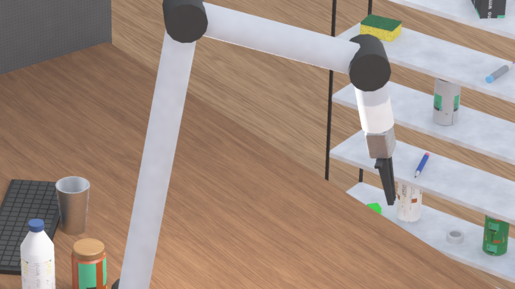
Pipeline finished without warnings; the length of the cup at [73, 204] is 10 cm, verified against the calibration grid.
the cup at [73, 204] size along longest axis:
10 cm
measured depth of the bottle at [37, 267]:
321 cm
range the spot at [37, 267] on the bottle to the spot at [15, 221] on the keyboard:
27 cm
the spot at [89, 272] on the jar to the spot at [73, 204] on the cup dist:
22 cm
